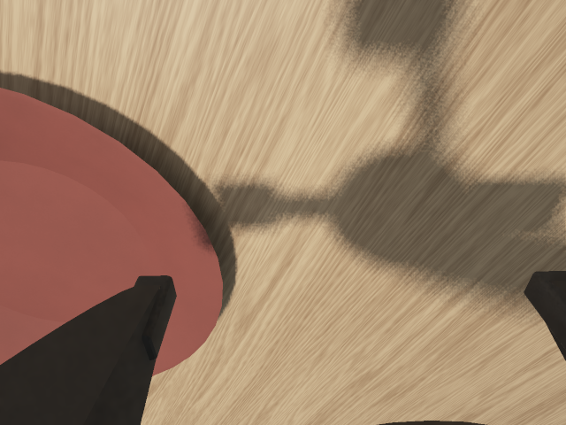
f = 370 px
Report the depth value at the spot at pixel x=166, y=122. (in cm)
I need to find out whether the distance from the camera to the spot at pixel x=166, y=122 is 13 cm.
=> 17.2 cm.
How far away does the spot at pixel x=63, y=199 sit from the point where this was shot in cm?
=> 19.2 cm.
